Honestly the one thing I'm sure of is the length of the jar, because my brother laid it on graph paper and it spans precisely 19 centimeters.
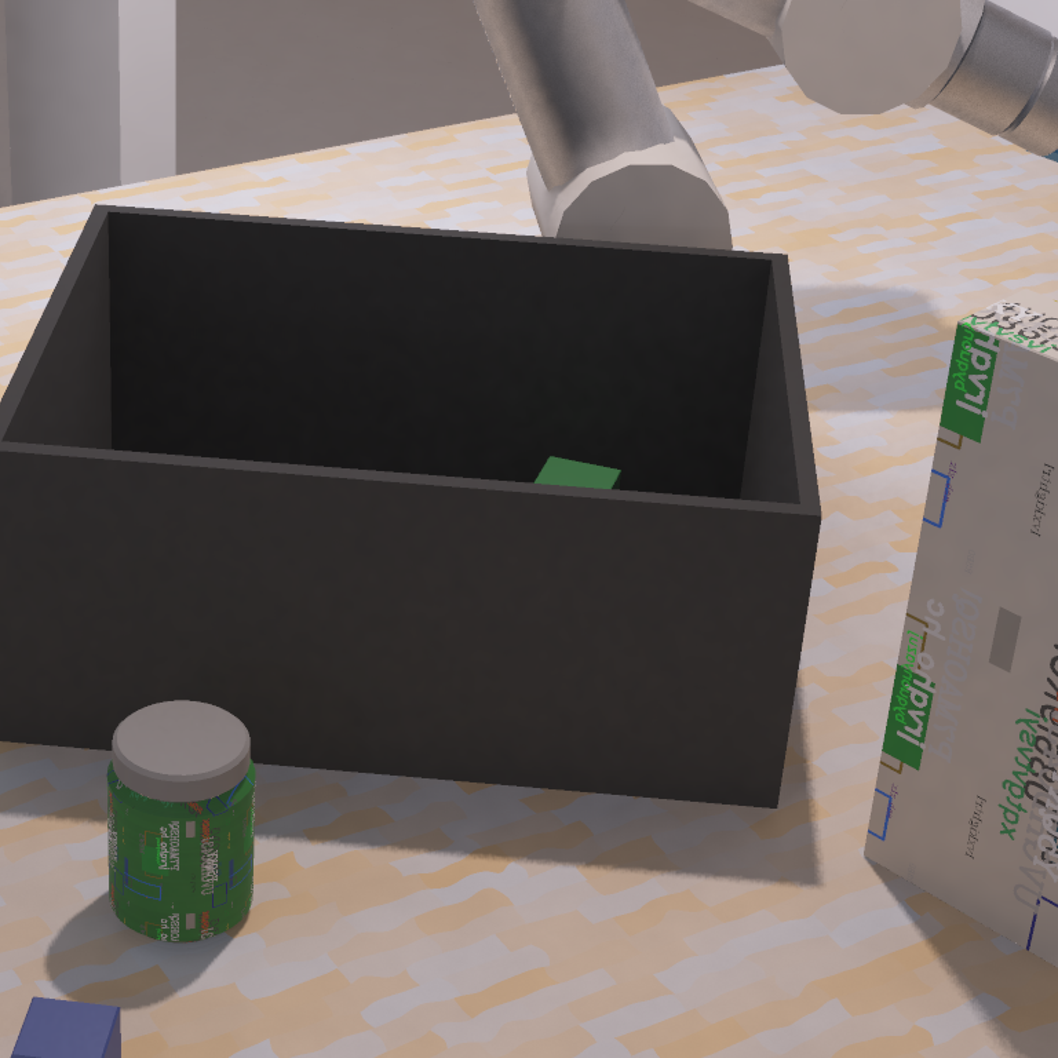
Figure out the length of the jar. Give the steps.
True size = 19.0 cm (given)
There's nothing to calculate: the length is 19.0 cm.
